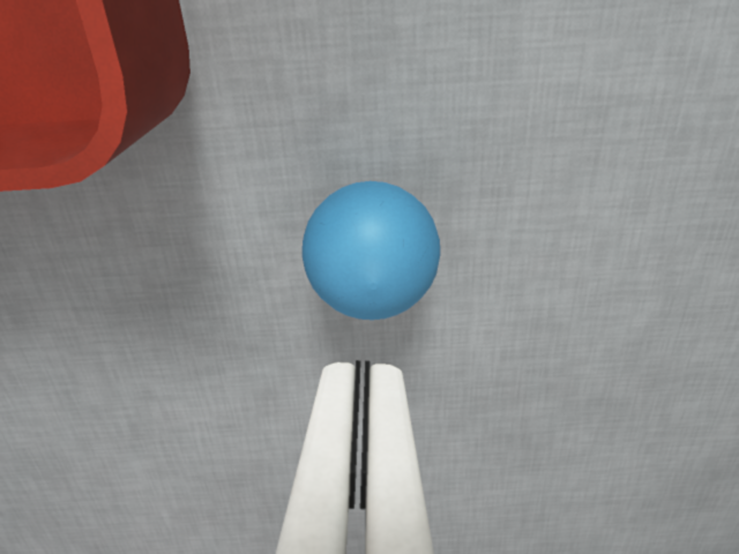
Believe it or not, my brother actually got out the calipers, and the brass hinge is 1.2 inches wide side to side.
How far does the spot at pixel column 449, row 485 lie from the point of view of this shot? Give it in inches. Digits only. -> 9
